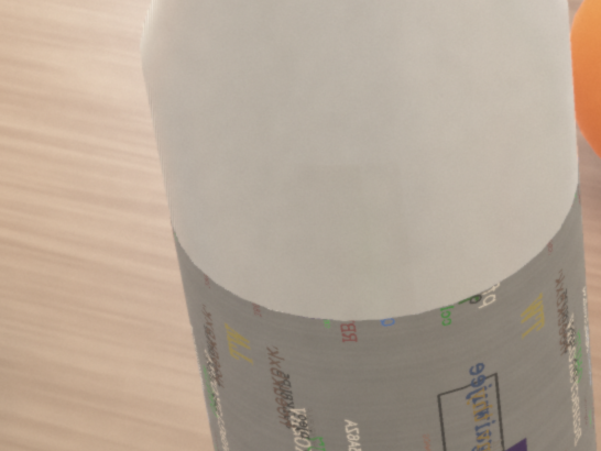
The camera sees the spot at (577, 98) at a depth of 721 mm.
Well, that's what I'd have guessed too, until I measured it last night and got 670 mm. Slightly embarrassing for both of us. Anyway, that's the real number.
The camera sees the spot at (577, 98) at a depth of 670 mm.
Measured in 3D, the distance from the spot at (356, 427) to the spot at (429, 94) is 69 mm.
